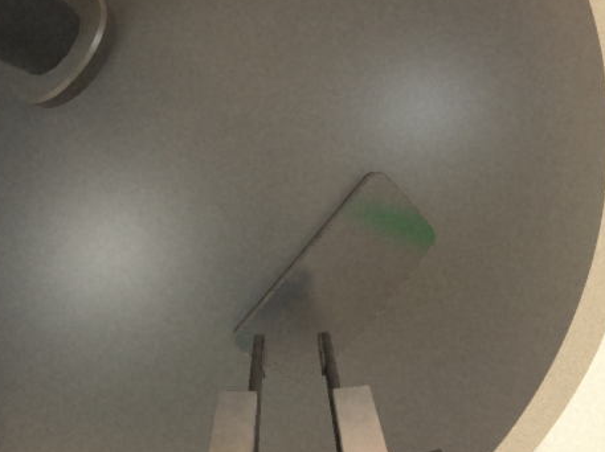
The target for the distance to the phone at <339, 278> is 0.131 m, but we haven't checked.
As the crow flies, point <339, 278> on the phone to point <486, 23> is 0.271 m.
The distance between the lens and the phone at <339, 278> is 0.174 m.
